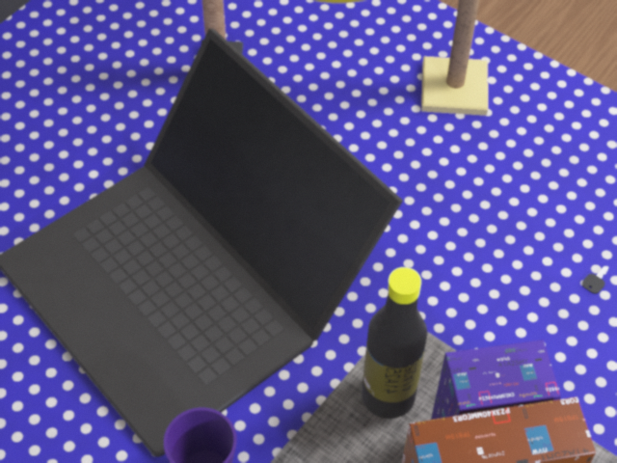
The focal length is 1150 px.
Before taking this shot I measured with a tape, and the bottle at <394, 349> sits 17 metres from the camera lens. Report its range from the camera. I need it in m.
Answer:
17 metres can't be right. It looks like about 1.136 metres.
